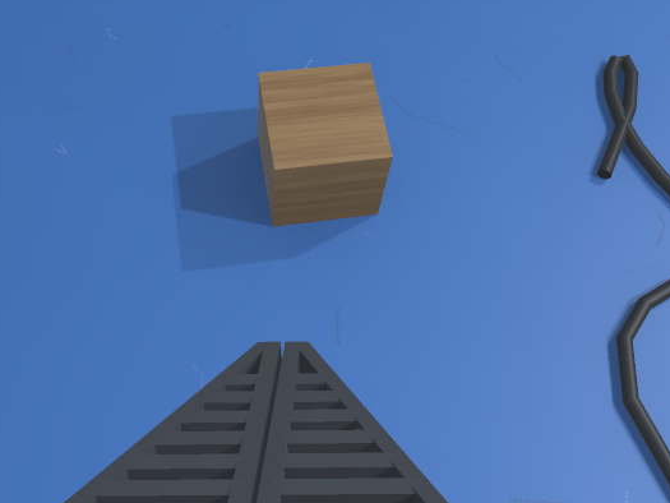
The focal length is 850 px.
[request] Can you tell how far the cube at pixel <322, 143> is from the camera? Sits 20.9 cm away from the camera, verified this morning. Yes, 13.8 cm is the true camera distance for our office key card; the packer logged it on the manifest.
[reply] 20.9 cm
